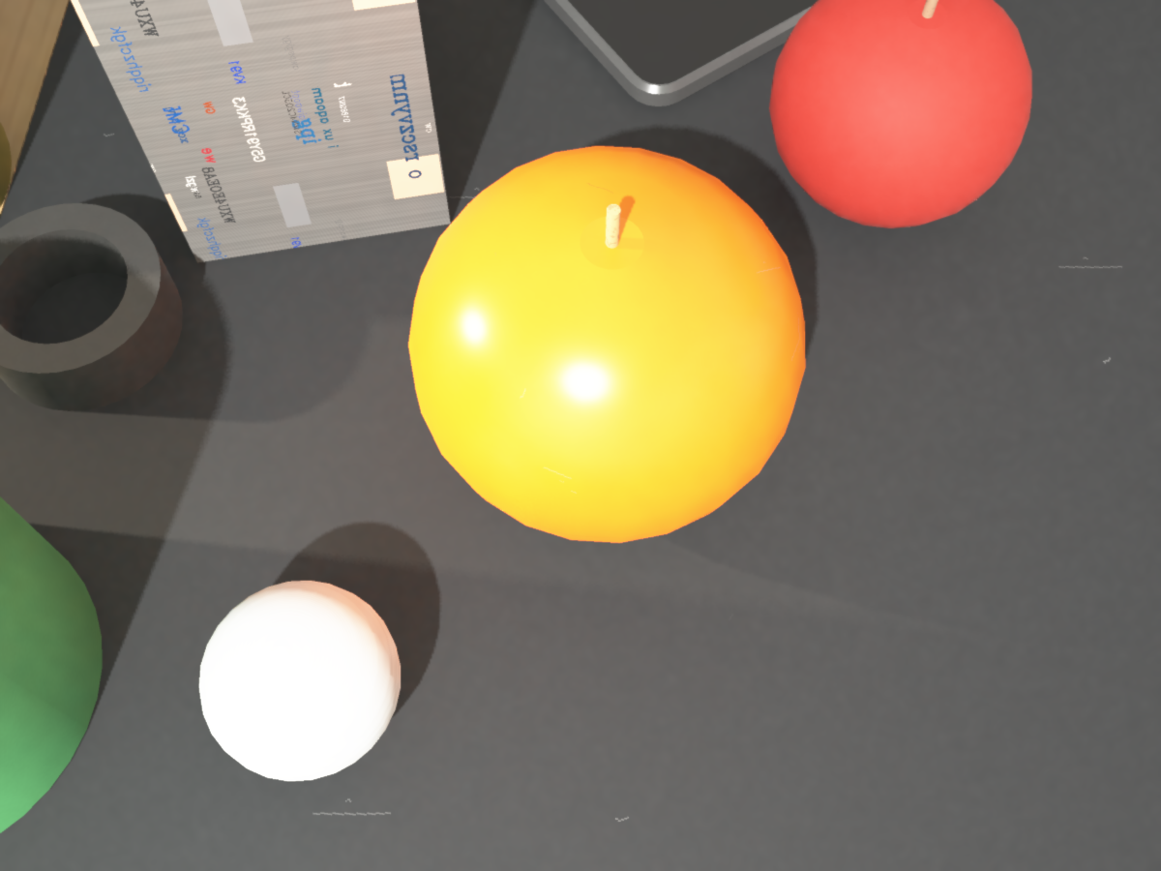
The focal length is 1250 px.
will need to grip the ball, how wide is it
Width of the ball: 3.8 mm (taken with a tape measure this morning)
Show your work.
3.8 mm can't be right, so I'll go by the picture.
Depth ≈ 24.6 cm
Edge pixels: (209, 726), (390, 635)
Size in pixels = √((390 − 209)² + (726 − 635)²) = 203 px
True size = depth × size in pixels / focal length = 24.6 × 203 / 1250 = 4.0 cm
